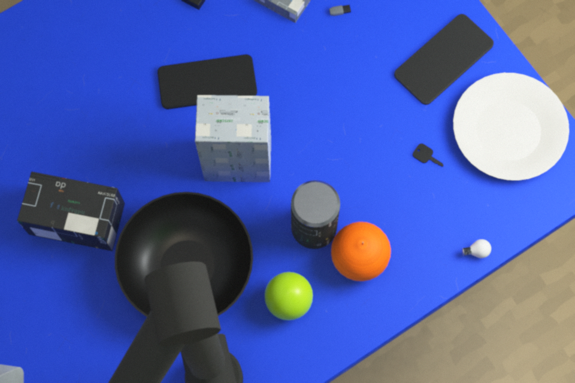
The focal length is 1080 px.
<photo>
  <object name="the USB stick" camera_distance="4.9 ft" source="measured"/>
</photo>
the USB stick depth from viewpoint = 4.9 ft.
